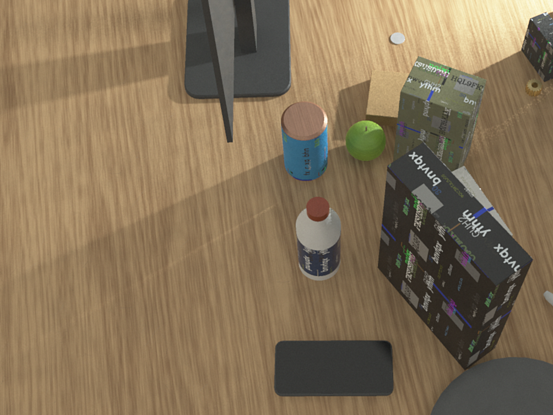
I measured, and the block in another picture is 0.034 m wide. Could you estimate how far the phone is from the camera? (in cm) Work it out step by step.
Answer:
Physical size ≈ 7.7 cm
Opposite edges: (334, 340), (334, 395)
Size in the image = 395 - 340 = 55 px
Focal length ≈ 950 px
Depth = focal length * physical size / size in the image = 950 * 7.7 / 55 = 133.0 cm
